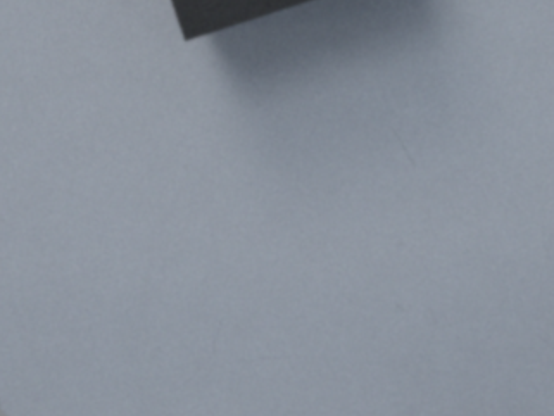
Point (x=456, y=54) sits 35.1 cm from the camera.
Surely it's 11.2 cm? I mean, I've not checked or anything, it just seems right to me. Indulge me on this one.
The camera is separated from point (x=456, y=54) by 35.1 cm.
